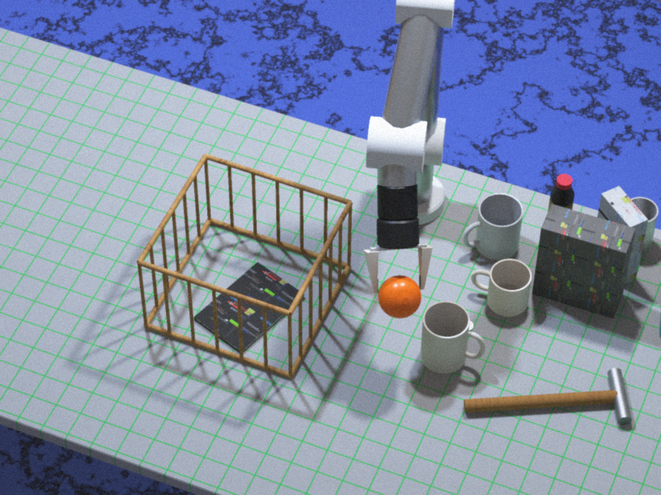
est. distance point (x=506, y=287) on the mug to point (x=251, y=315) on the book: 0.5 m
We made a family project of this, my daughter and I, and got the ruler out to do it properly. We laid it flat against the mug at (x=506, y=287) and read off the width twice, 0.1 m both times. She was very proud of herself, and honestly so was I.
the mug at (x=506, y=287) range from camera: 4.1 m
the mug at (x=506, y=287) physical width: 0.1 m
